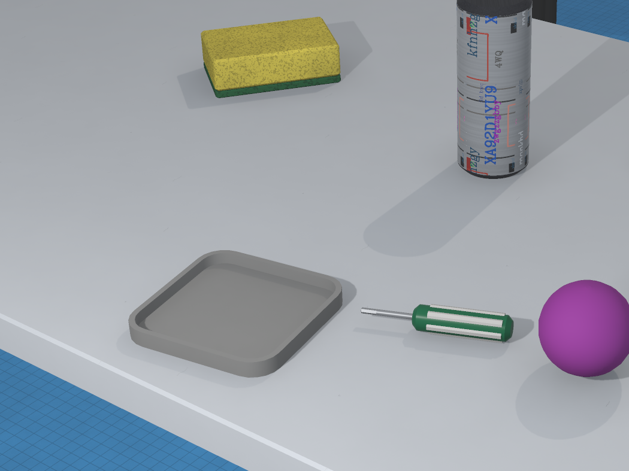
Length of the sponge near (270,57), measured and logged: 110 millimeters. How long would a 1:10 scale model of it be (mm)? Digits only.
11
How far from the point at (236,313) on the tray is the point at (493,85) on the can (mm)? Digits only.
247
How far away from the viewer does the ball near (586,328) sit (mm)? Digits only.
827
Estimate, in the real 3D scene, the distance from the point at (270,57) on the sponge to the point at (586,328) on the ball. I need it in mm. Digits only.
462
